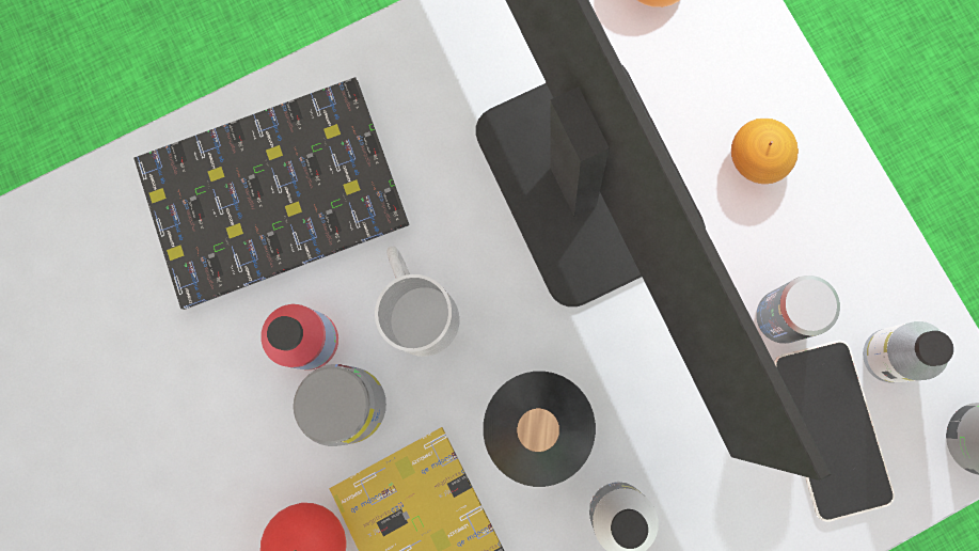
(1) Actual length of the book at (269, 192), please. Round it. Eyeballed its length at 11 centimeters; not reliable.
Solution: 24 centimeters
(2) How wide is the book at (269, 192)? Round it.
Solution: 16 centimeters
